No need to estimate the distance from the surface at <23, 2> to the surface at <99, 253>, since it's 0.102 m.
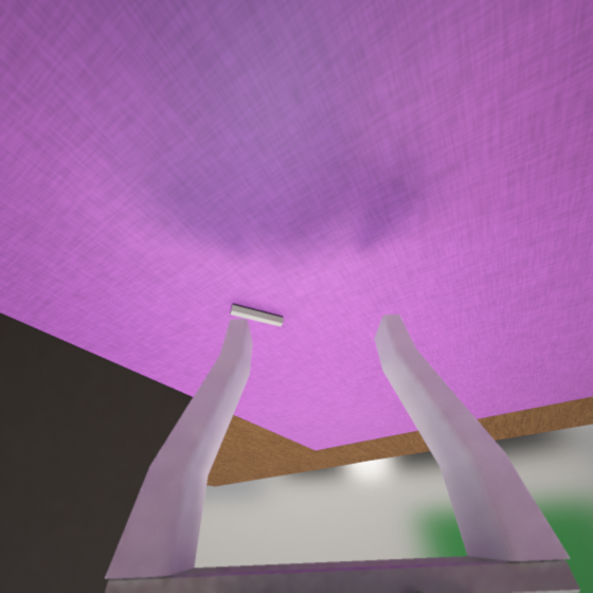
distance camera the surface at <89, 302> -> The surface at <89, 302> is at a depth of 0.186 m.
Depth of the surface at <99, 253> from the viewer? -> The surface at <99, 253> is at a depth of 0.156 m.
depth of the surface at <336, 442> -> The surface at <336, 442> is at a depth of 0.454 m.
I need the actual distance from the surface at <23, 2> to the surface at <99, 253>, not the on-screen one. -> Going straight from the surface at <23, 2> to the surface at <99, 253> covers 0.102 m.
